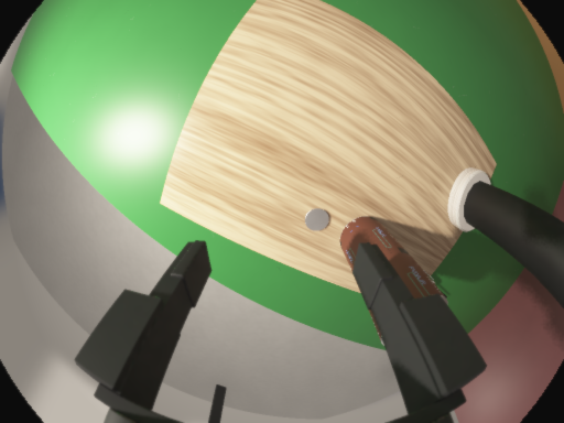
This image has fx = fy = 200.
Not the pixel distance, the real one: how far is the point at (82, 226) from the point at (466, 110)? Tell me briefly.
That's roughly 82.9 in.
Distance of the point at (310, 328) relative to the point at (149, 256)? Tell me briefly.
Around 49.8 in, point to point.
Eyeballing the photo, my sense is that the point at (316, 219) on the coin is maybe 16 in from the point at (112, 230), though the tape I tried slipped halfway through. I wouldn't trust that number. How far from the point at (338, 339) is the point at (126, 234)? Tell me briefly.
About 71.6 in apart.
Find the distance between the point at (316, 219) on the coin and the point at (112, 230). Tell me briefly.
~58.5 in
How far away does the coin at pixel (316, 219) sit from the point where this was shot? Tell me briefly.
Approximately 8.1 in.
